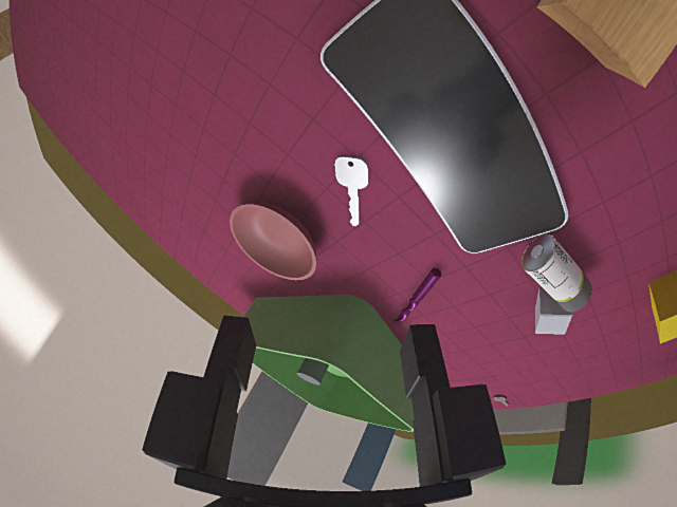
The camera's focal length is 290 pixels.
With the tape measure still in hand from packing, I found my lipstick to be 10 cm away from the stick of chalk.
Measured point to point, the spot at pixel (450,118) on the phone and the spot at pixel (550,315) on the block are 14 cm apart.
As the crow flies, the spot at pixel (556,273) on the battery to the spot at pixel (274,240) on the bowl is 22 cm.
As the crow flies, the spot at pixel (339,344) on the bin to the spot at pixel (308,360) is 13 cm.
